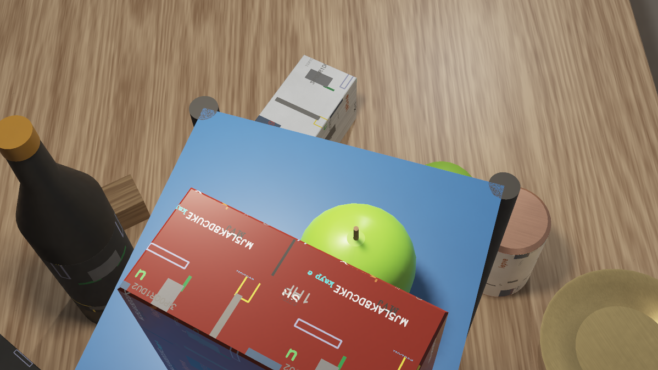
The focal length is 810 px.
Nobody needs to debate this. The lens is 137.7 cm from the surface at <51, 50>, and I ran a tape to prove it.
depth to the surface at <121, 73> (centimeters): 134.8
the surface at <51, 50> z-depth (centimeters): 137.7
